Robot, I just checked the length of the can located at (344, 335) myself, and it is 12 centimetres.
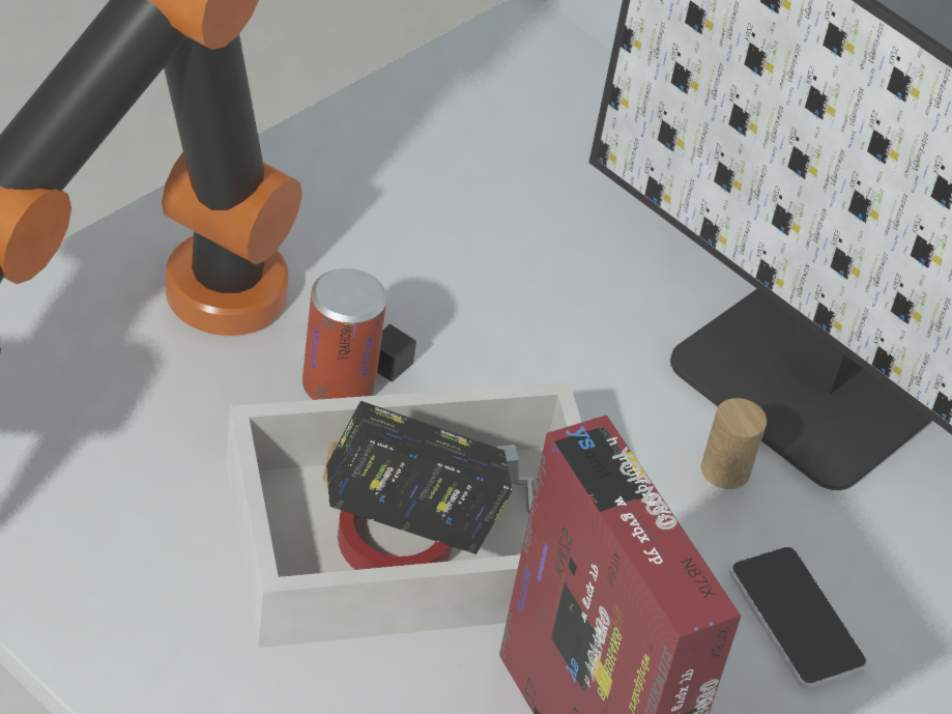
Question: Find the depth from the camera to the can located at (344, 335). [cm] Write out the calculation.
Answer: Actual size = 12.0 cm (your figure)
Edge pixels: (338, 396), (351, 269)
Size in the image = √((351 - 338)² + (396 - 269)²) = 128 px
Focal length ≈ 2420 px
Distance from the camera = focal length × actual size / size in the image = 2420 × 12.0 / 128 = 226.9 cm
